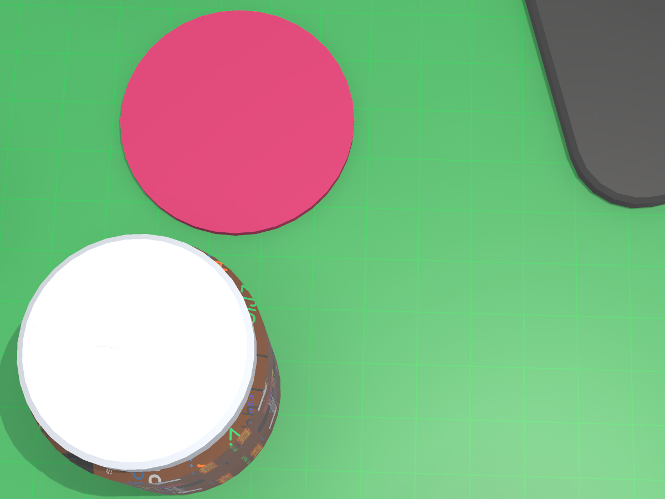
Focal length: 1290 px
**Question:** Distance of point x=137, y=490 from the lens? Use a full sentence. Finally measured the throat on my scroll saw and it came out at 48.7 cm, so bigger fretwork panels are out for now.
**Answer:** The distance from the camera to point x=137, y=490 is 47.2 cm.

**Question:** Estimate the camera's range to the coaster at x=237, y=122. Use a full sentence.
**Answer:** The depth at the coaster at x=237, y=122 is 50 cm.

